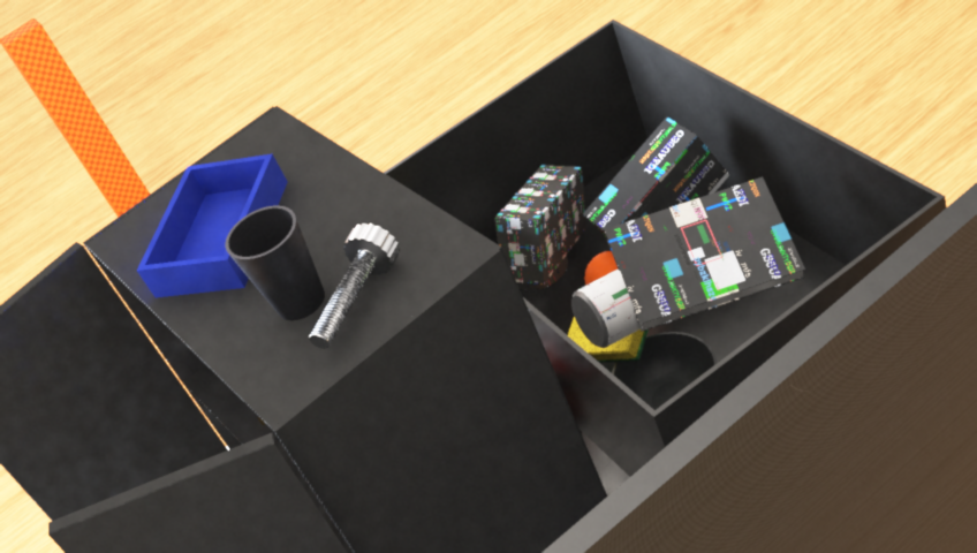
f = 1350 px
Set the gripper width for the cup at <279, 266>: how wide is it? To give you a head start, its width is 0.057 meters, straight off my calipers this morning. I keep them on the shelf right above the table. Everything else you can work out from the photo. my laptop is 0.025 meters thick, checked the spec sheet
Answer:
0.057 meters
